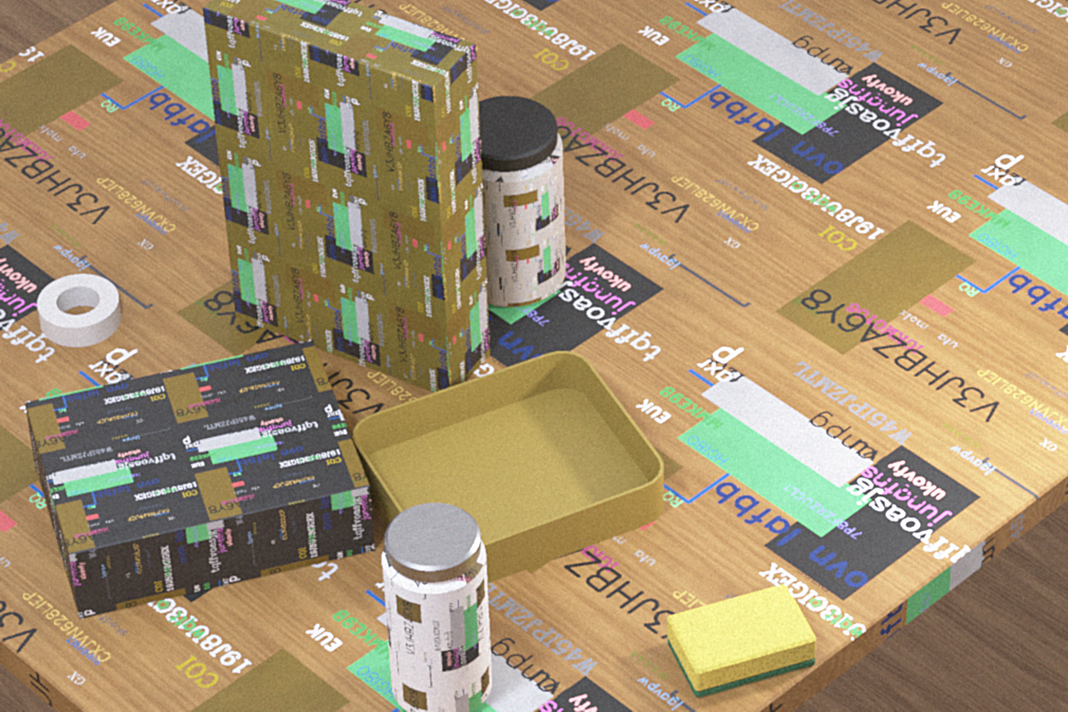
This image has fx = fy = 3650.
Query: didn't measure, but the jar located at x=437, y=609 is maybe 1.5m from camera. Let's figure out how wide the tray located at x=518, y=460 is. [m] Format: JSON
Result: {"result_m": 0.2}
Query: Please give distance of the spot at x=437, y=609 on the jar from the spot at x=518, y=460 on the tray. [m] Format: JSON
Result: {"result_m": 0.3}
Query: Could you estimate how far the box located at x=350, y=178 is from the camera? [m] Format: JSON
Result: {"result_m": 2.5}
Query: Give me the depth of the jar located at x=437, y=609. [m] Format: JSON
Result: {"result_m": 2.3}
